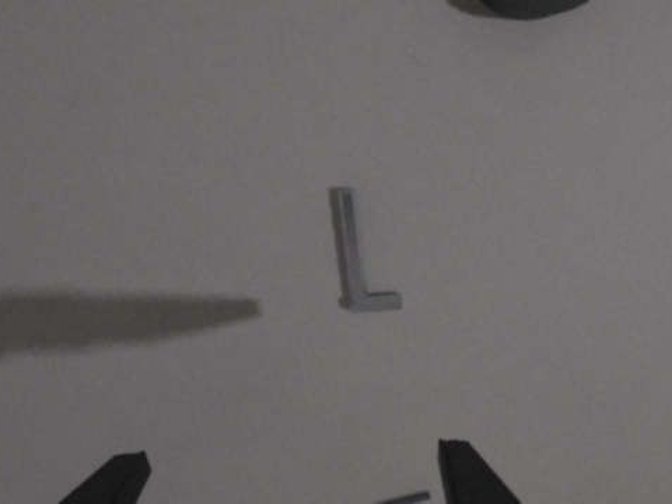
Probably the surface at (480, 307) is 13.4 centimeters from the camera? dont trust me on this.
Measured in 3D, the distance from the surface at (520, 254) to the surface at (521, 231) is 0.9 centimeters.
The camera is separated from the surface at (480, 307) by 16.3 centimeters.
